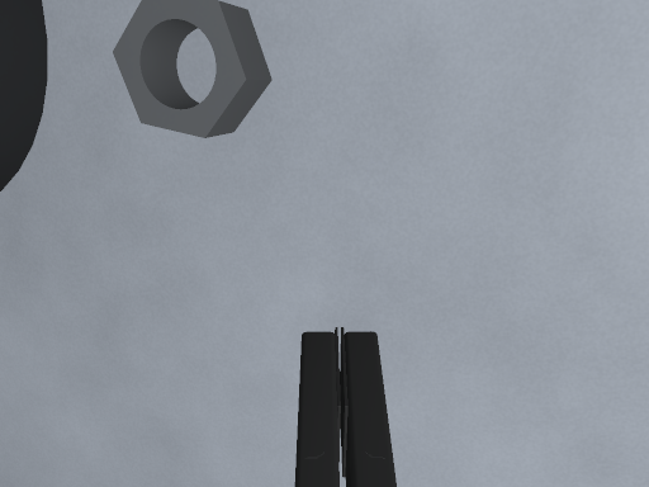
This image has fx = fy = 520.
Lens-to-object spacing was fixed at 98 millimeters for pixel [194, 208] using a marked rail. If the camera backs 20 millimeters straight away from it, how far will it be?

118 millimeters.

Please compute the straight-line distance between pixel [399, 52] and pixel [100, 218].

66 millimeters.

